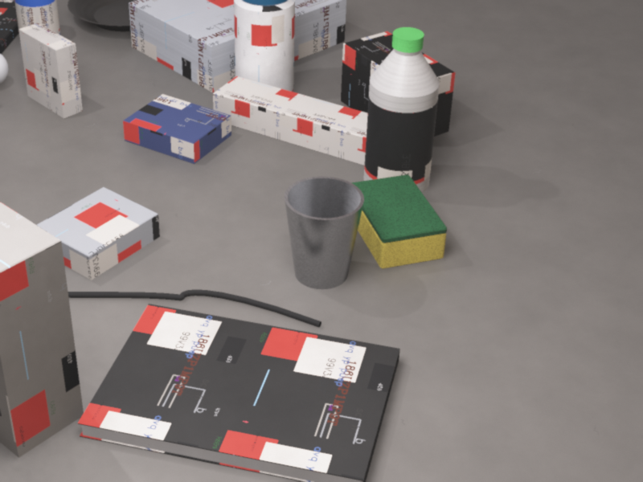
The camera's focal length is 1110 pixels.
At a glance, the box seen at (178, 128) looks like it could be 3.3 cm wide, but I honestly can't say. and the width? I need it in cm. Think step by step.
Distance ≈ 121.0 cm
Edge pixels: (132, 114), (221, 142)
Apparent size = √((221 - 132)² + (142 - 114)²) = 93 px
Physical size = distance × apparent size / focal length = 121.0 × 93 / 1110 = 10.1 cm
